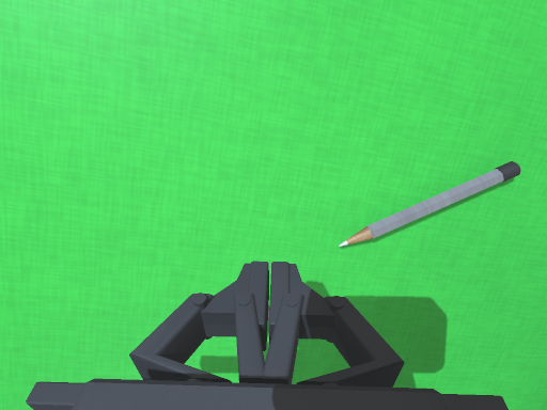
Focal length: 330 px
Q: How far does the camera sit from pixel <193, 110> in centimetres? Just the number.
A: 15
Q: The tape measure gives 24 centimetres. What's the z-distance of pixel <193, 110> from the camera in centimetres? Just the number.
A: 24
